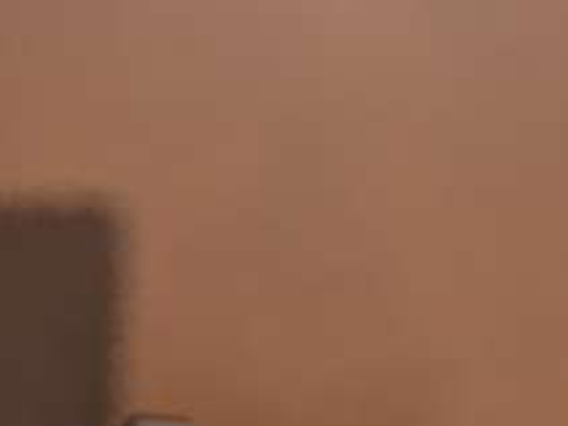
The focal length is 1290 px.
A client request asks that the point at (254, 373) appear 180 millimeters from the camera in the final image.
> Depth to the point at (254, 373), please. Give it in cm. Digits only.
23.3
